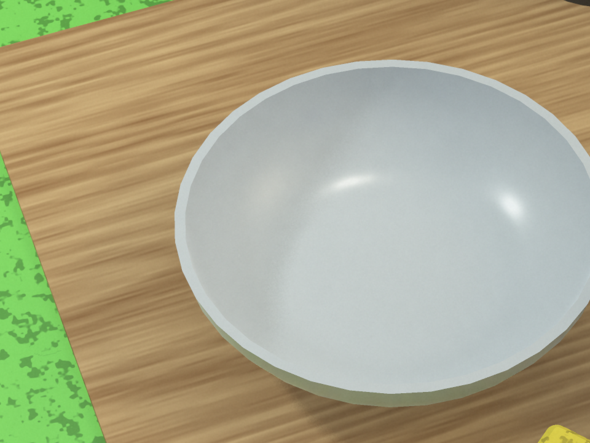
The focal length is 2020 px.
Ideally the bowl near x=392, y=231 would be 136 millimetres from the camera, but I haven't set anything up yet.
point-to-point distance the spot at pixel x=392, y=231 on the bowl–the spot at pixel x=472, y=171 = 31 millimetres
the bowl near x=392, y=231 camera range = 599 millimetres
